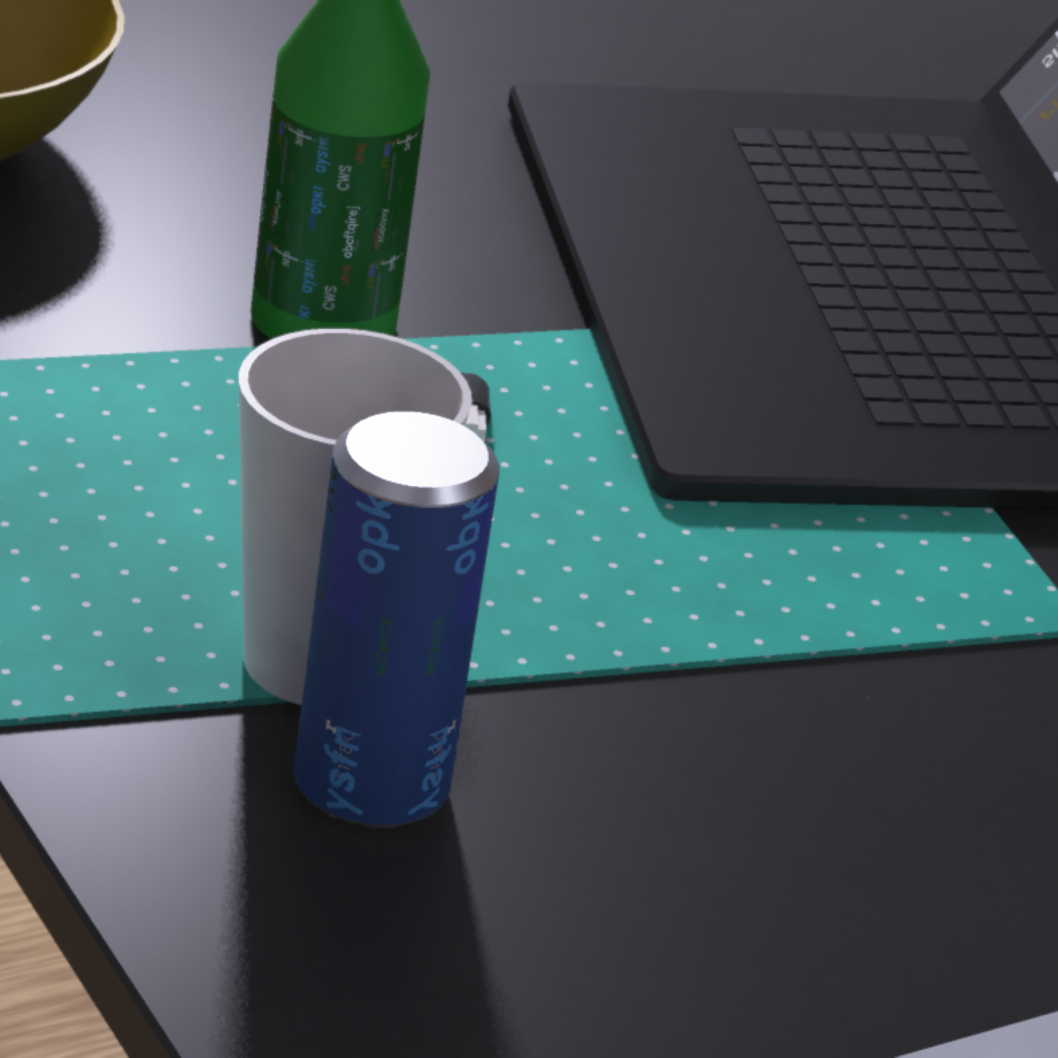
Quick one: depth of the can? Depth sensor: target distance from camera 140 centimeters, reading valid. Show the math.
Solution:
Distance = 140.0 cm, as given
Answer: 140.0 cm
